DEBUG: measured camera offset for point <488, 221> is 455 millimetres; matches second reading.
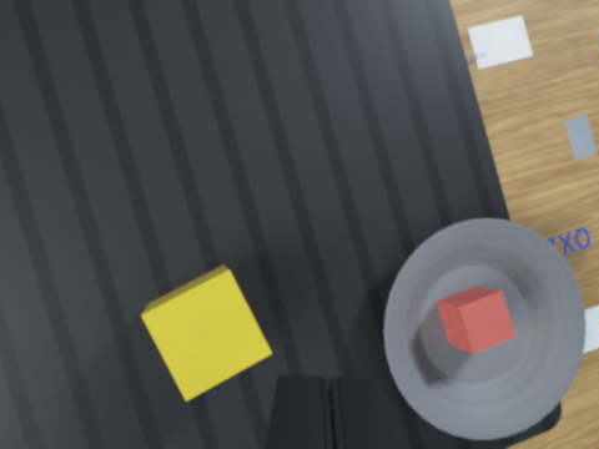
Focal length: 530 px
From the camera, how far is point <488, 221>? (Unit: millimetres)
455 millimetres.
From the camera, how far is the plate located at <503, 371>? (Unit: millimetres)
478 millimetres.
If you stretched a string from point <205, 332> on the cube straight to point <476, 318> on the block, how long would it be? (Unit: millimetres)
218 millimetres.
